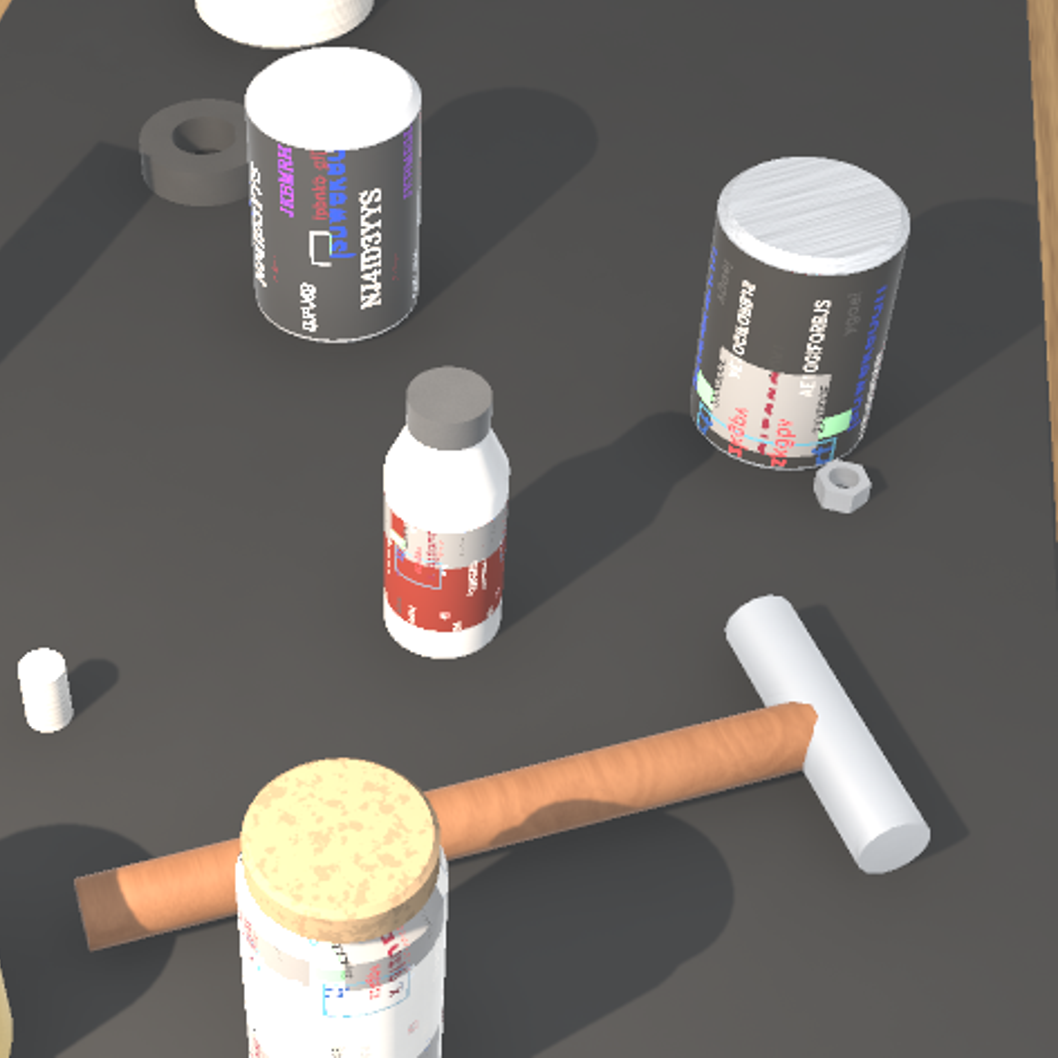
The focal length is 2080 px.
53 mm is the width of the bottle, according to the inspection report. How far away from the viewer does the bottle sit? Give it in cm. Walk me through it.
True size: about 5.3 cm (given)
Edges: (387, 511), (506, 514)
Size in pixels = sqrt((506 - 387)^2 + (514 - 511)^2) = 119 px
Distance from the camera = focal length * true size / size in pixels = 2080 * 5.3 / 119 = 92.6 cm
